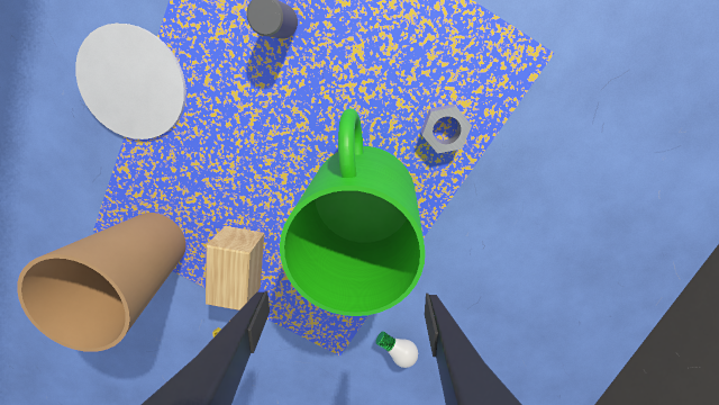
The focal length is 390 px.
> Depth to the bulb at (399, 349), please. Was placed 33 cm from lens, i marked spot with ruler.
33 cm.
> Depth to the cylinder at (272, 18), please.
22.7 cm.
